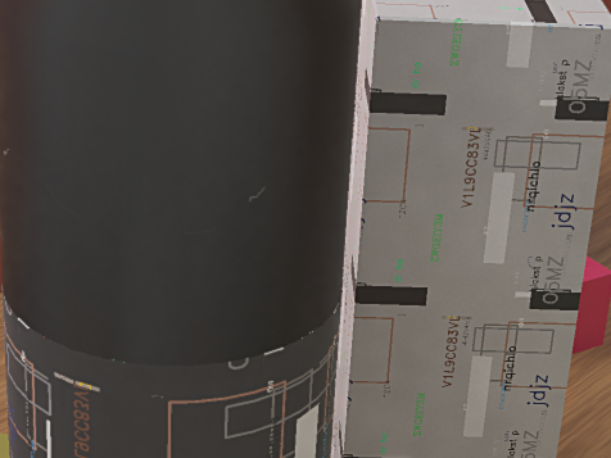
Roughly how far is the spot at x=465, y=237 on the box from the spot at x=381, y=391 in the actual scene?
My estimate is 6.1 cm.
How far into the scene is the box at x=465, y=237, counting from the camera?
That's 46.4 cm.
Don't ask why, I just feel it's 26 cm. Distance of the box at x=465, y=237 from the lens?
46.4 cm from the camera.
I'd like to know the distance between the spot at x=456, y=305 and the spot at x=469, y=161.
It's about 5 cm.
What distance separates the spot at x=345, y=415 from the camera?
Looks like 49.4 cm.
